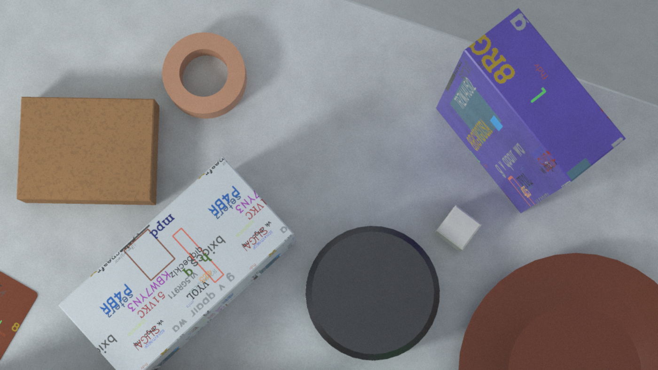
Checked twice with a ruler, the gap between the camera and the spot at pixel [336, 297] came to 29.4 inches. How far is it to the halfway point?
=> It works out to 14.7 inches.
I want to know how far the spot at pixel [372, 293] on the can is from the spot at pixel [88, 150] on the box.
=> I get 7.7 inches.
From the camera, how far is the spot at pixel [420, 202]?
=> It's 31 inches away.
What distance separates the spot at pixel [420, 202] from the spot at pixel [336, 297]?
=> 3.5 inches
